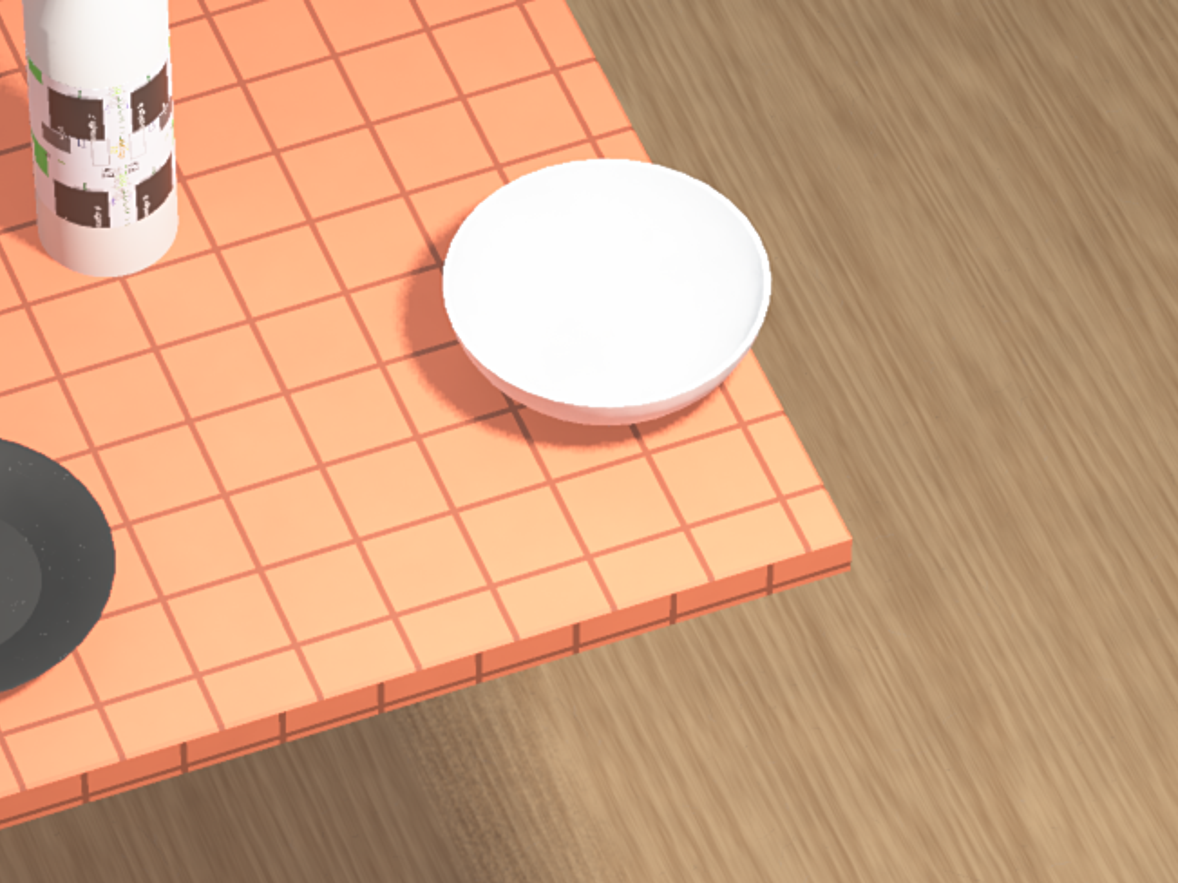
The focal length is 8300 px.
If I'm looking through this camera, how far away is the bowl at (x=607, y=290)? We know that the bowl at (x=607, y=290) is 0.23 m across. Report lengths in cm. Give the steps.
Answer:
True size ≈ 23.0 cm (your figure)
Opposite edges: (444, 292), (768, 292)
Apparent size = 768 − 444 = 324 px
Depth = focal length × true size / apparent size = 8300 × 23.0 / 324 = 589.2 cm
